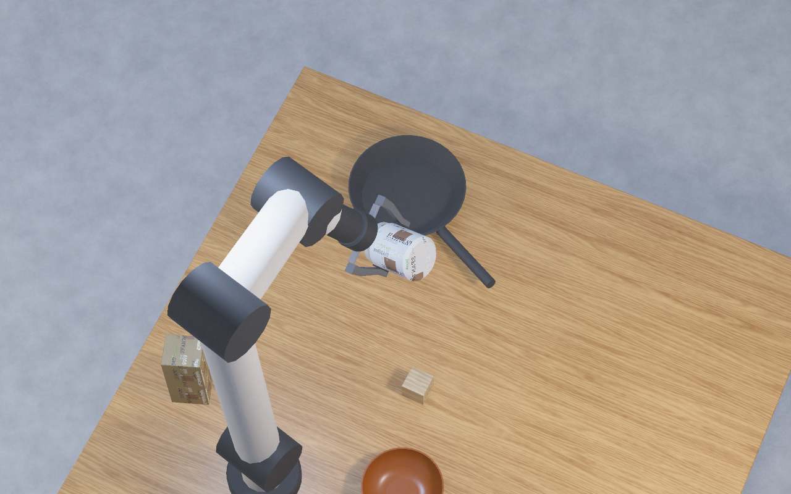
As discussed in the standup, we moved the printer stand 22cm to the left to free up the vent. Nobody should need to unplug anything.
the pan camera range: 390cm
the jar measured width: 11cm
